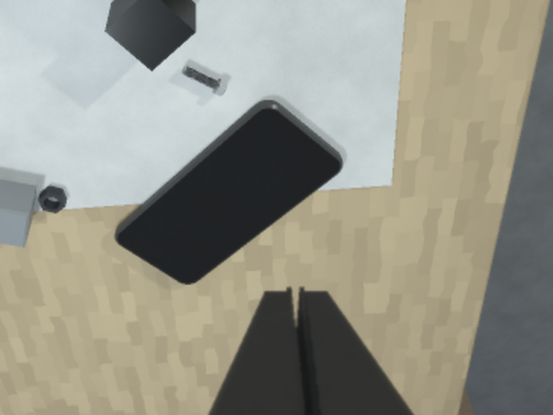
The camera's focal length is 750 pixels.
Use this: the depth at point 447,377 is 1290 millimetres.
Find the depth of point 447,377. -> 1290 millimetres
